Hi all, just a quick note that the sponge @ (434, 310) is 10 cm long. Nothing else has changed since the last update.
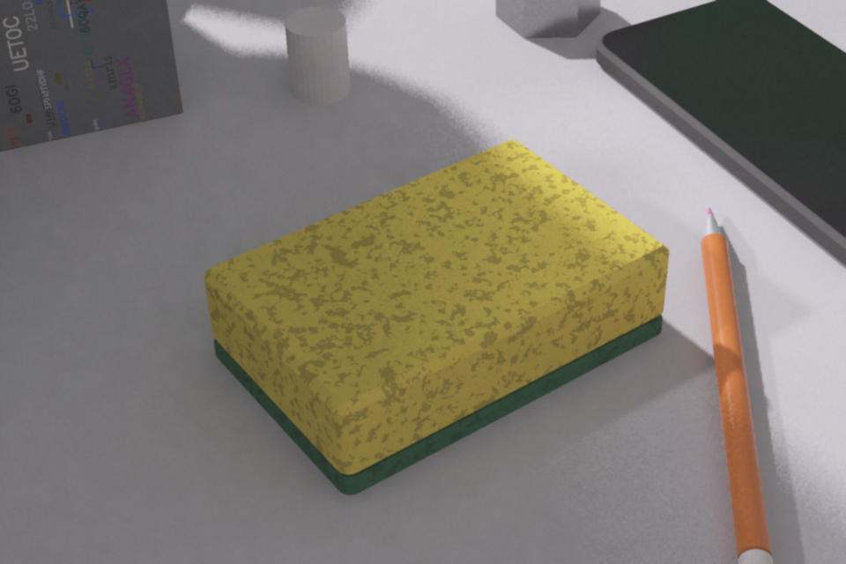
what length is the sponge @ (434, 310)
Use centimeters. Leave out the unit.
10

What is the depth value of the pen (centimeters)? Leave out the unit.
34.6

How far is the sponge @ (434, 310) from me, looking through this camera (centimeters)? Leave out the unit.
34.2

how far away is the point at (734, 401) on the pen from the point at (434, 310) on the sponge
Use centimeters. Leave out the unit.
7.3

